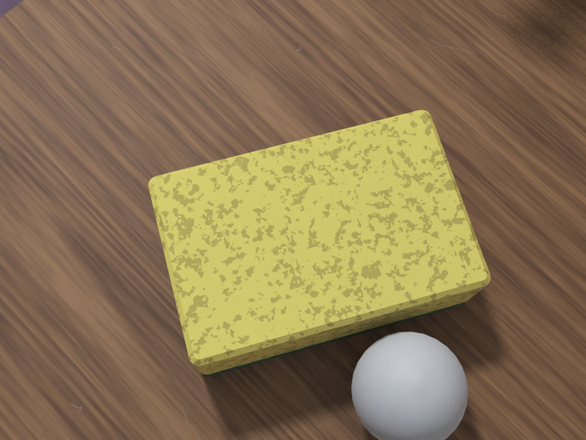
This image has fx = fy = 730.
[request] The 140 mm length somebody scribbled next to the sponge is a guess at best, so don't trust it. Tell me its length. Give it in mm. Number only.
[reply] 113
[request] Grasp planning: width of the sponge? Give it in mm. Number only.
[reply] 79
